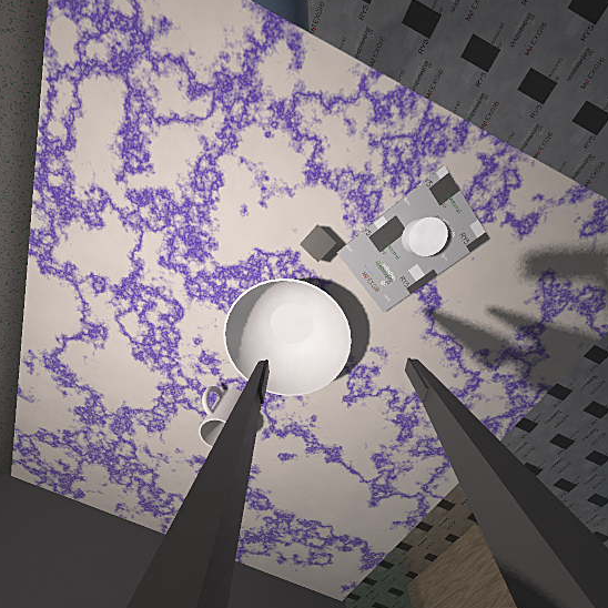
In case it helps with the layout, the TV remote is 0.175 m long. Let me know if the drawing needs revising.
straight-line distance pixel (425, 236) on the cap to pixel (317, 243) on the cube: 0.153 m
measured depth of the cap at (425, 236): 0.325 m
